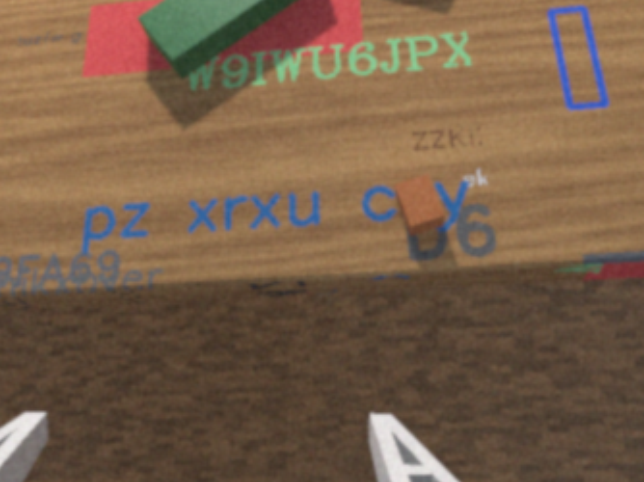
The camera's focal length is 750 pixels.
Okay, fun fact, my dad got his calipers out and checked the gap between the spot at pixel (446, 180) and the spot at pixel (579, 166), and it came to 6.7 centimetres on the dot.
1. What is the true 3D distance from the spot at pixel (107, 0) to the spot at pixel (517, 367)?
94.5 centimetres.
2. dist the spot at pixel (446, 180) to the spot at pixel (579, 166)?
6.7 centimetres.
